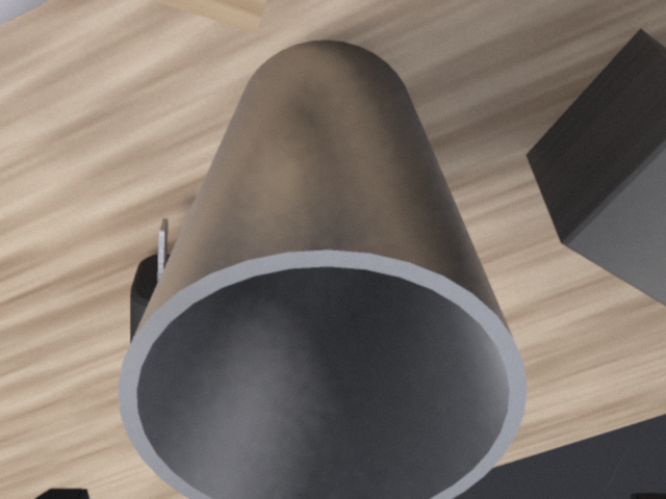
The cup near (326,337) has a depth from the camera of 18.9 cm.
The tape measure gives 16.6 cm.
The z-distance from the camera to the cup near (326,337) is 16.6 cm.
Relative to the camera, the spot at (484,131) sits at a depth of 19.4 cm.
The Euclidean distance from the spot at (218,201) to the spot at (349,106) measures 3.5 cm.
